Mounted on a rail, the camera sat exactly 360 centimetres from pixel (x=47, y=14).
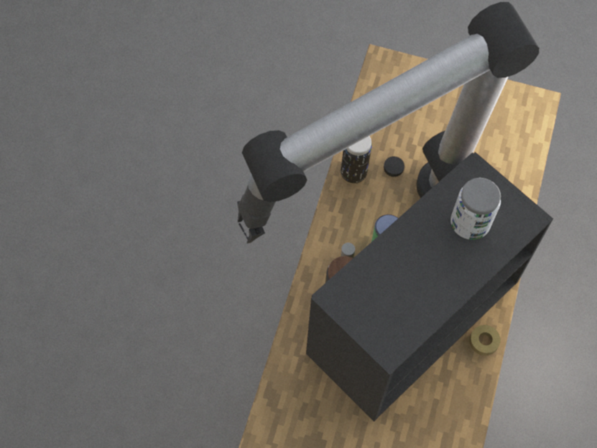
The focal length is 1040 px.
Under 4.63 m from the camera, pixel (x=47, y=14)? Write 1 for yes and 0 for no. 1
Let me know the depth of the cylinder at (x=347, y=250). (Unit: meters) 2.46 m
